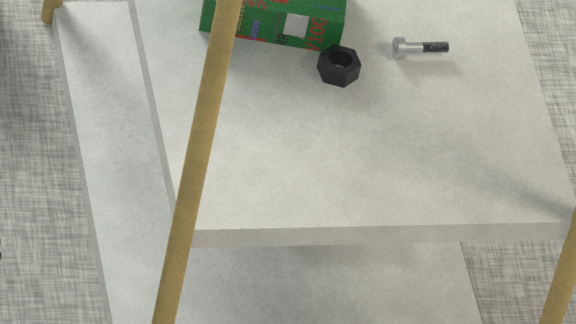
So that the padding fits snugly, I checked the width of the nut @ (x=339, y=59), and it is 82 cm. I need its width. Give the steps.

82 cm can't be right, so I'll go by the picture.
Depth: about 248.8 cm
Edges: (317, 60), (359, 71)
Size in pixels = sqrt((359 - 317)^2 + (71 - 60)^2) = 43 px
Focal length: about 3660 px
Actual size = depth * size in pixels / focal length = 248.8 * 43 / 3660 = 2.9 cm
